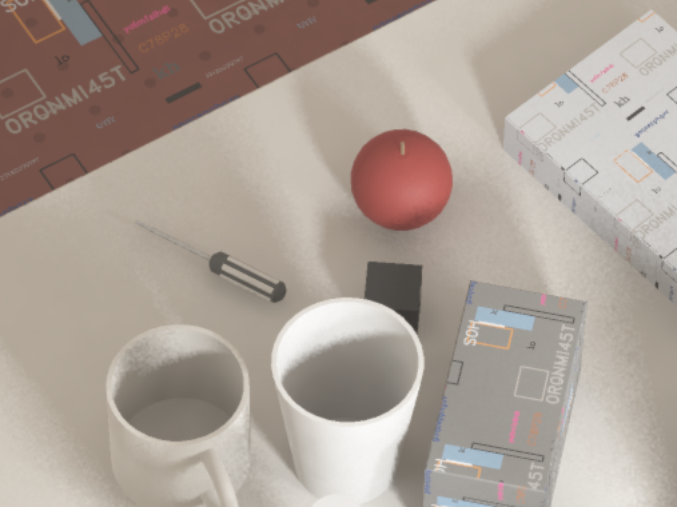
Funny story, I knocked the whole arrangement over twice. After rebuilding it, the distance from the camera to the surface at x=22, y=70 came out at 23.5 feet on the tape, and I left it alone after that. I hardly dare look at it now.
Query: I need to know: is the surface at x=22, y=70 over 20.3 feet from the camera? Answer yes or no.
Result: Yes.
